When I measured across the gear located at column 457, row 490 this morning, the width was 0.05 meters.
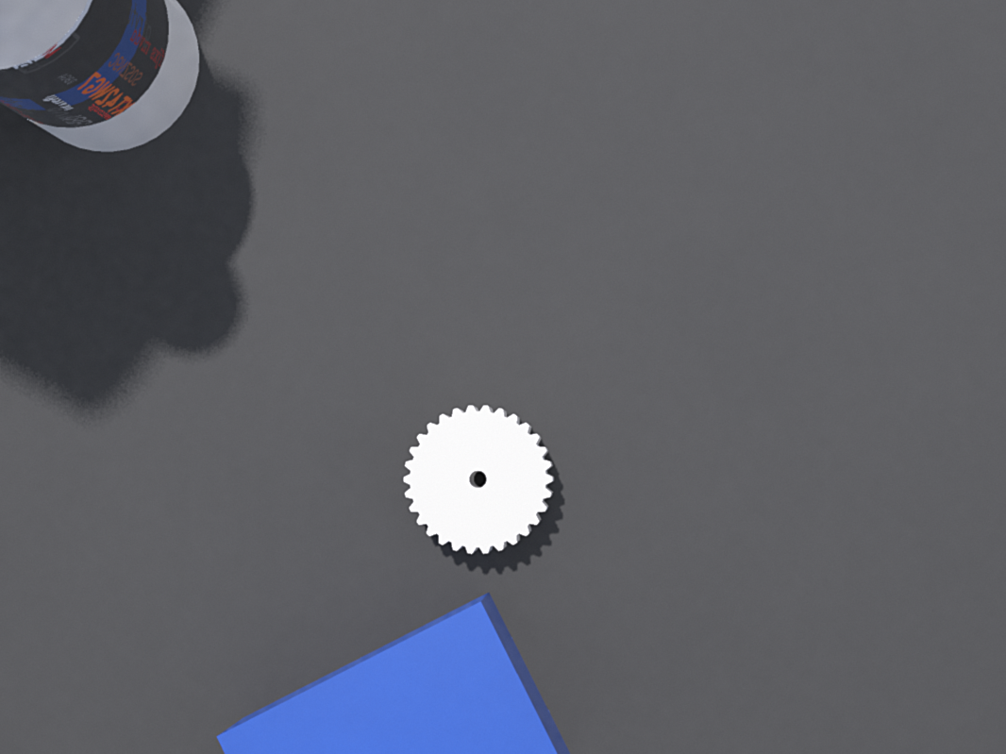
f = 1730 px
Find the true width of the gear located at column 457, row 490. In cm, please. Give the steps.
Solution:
Real size = 5.0 cm (your figure)
Answer: 5.0 cm
